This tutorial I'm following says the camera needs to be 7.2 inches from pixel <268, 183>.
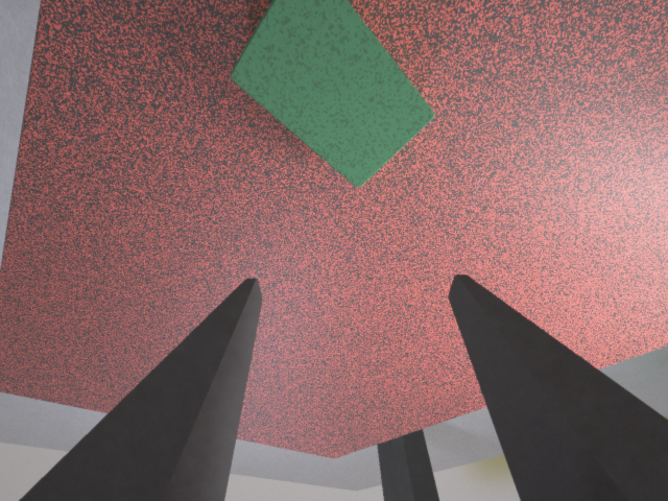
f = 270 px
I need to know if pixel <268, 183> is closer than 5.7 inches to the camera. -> Nope
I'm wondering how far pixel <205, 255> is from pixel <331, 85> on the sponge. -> Going straight from pixel <331, 85> on the sponge to pixel <205, 255> covers 8.2 inches.
